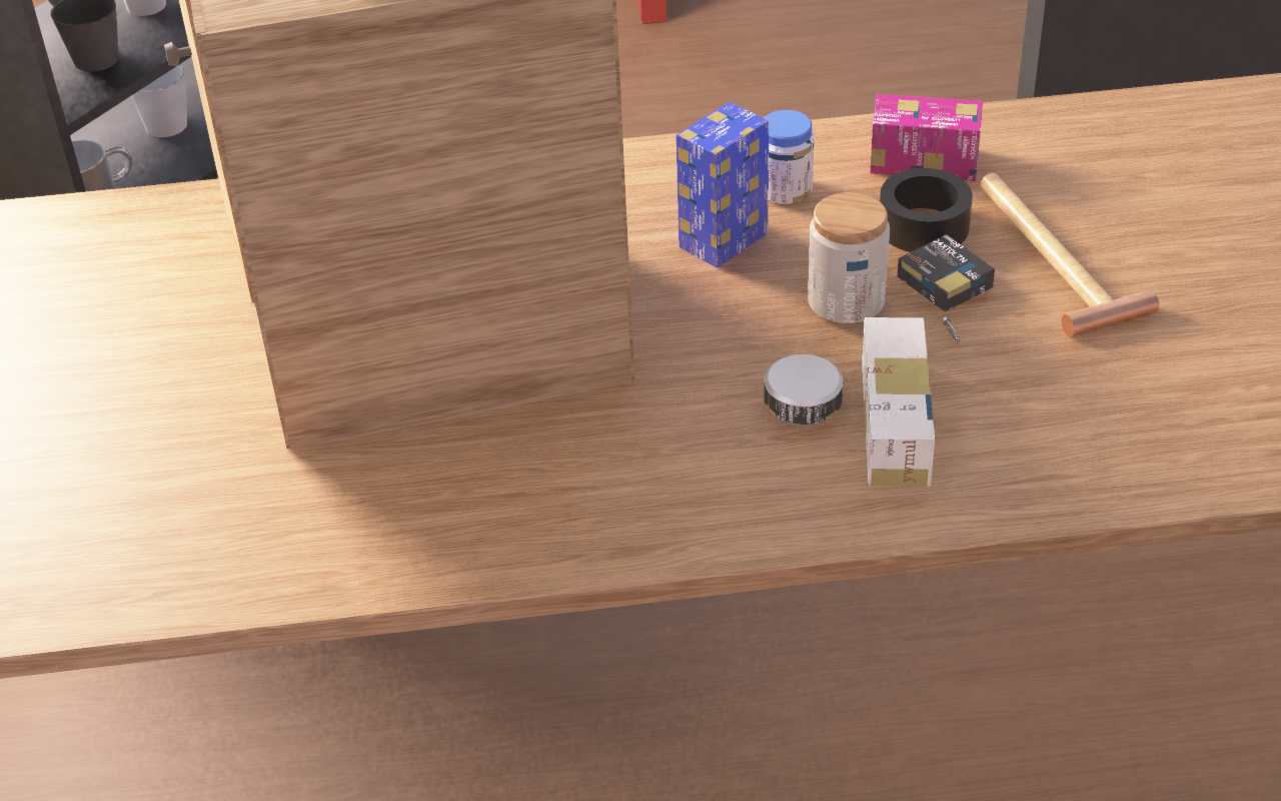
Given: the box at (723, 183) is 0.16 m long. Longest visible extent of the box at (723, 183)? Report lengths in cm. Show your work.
Actual size ≈ 16.0 cm (your figure)
Answer: 16.0 cm
